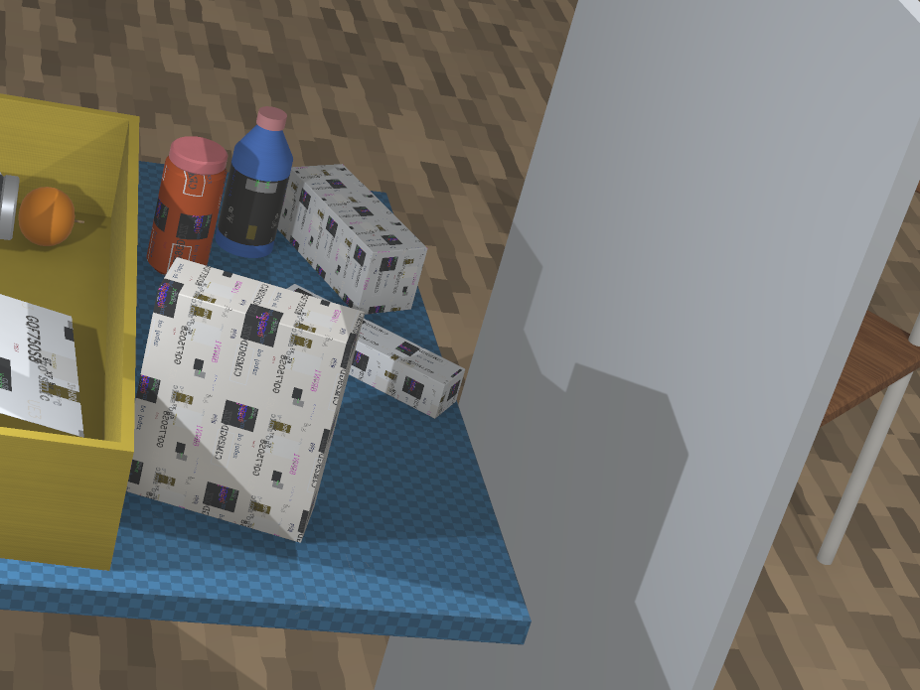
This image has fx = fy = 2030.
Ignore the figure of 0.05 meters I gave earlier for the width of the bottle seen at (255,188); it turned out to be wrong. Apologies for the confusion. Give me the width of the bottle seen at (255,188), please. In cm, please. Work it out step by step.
Depth ≈ 211.1 cm
Edge pixels: (229, 175), (286, 188)
Size in pixels = √((286 − 229)² + (188 − 175)²) = 58 px
Actual size = depth × size in pixels ÷ focal length = 211.1 × 58 ÷ 2030 = 6.0 cm
